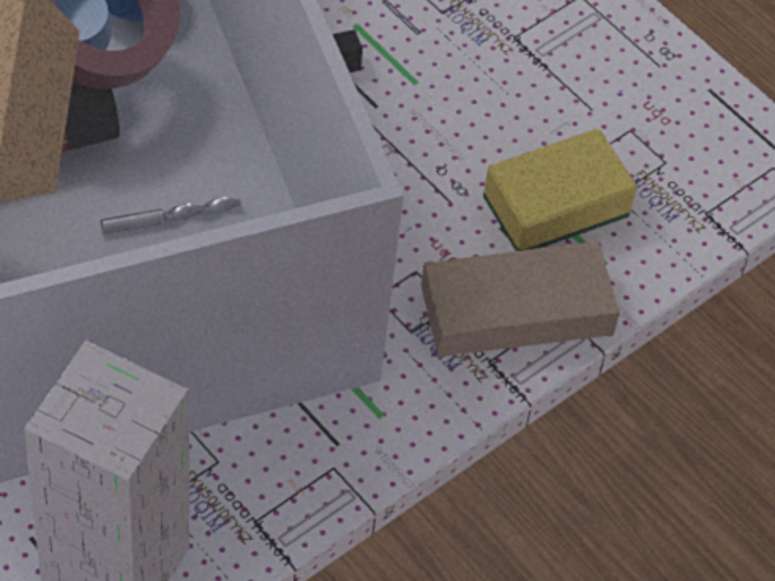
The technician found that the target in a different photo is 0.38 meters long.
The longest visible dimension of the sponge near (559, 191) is 0.1 meters.
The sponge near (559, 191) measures 0.07 meters across.
